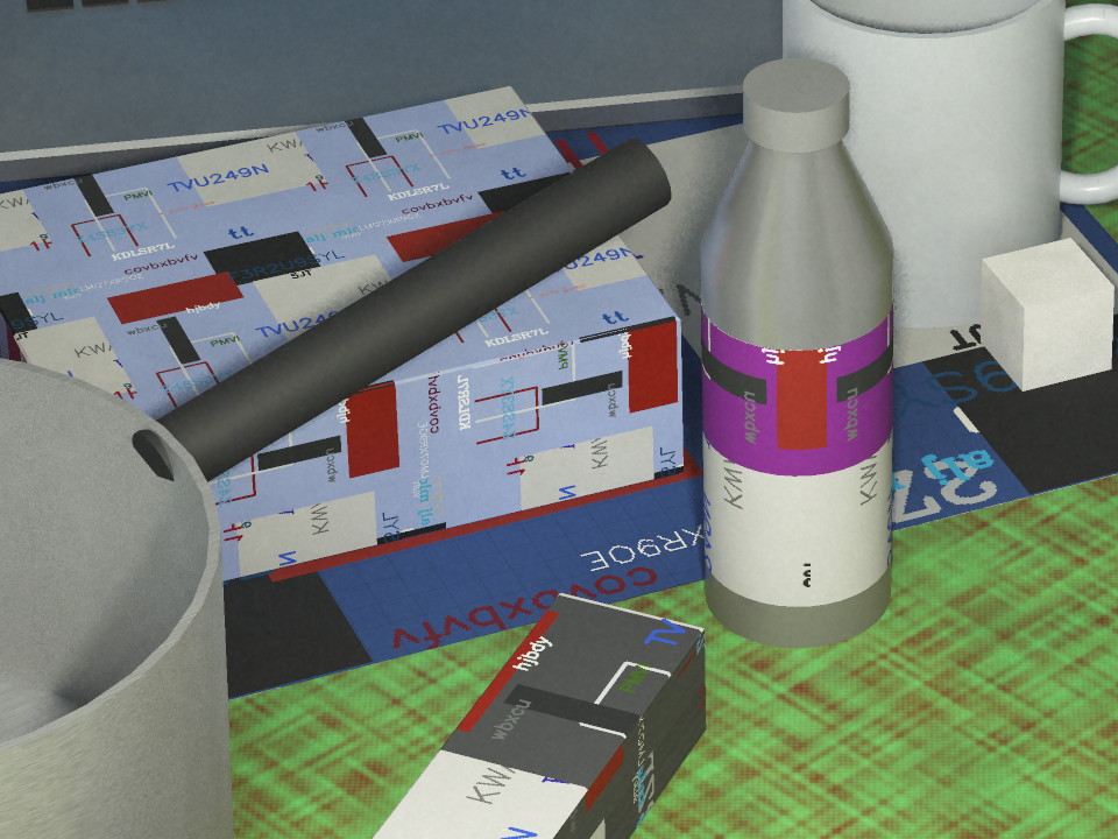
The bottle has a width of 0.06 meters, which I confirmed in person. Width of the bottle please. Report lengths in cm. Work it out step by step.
Real span = 6.0 cm (from the question)
So the width is 6.0 cm.
